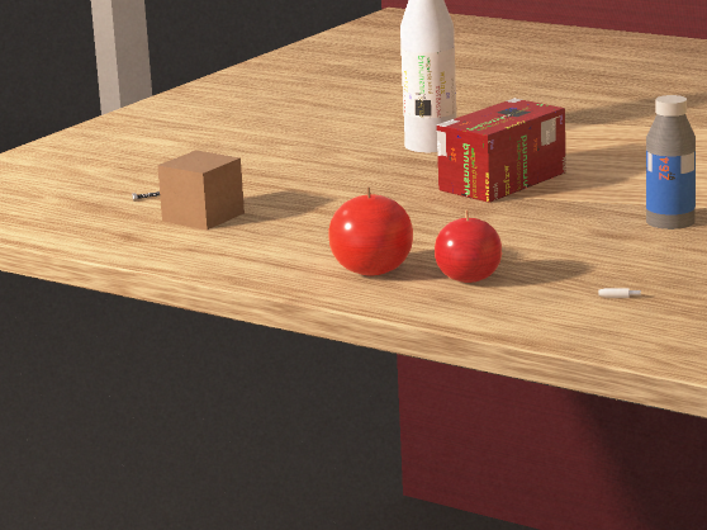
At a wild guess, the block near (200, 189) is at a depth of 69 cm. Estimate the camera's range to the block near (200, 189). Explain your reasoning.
Physical span ~ 8.2 cm
Edge pixels: (159, 193), (240, 186)
Apparent span = sqrt((240 - 159)**2 + (193 - 186)**2) = 81 px
Focal length ~ 1980 px
Depth = focal length * physical span / apparent span = 1980 * 8.2 / 81 = 200.4 cm
